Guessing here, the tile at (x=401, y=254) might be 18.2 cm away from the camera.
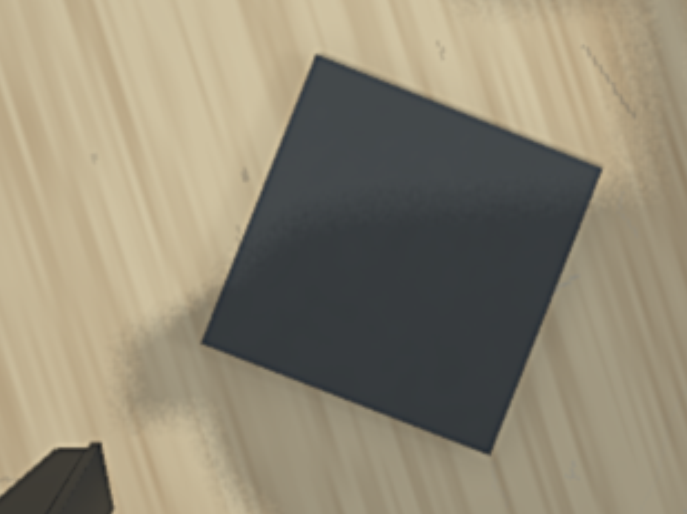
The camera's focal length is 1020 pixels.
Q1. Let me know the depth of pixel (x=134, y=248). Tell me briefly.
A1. Depth: 19.3 cm.

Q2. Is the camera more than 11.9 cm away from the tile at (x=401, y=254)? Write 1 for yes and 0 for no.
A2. 1

